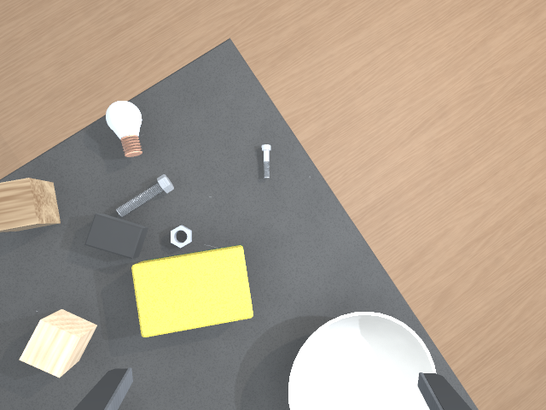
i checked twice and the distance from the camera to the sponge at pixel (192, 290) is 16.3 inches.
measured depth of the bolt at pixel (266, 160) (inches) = 18.2
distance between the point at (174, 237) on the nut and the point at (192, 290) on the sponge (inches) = 2.9
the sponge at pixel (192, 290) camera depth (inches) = 16.3
